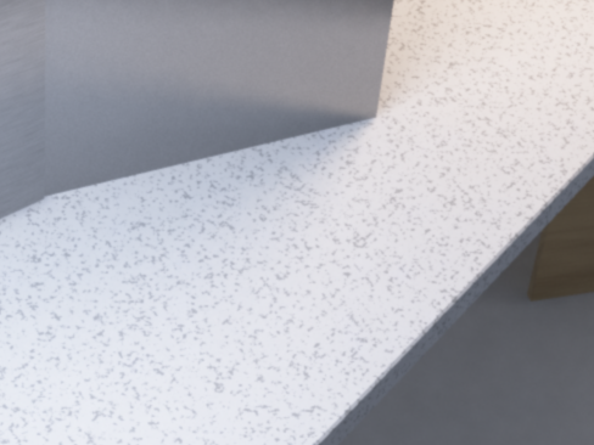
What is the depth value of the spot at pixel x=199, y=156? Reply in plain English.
1.53 m.
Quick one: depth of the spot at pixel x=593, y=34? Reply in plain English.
Somewhere near 1.7 m.
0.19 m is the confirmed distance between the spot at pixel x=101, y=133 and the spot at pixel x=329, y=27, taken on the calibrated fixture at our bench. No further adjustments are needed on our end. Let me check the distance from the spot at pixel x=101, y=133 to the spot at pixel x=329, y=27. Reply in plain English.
It comes to 0.19 m.
